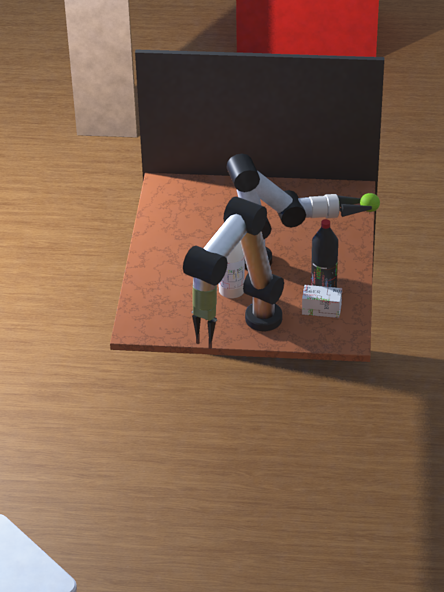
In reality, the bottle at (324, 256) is 0.09 m wide.
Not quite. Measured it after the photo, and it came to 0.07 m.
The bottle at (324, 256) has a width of 0.07 m.
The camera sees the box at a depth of 4.41 m.
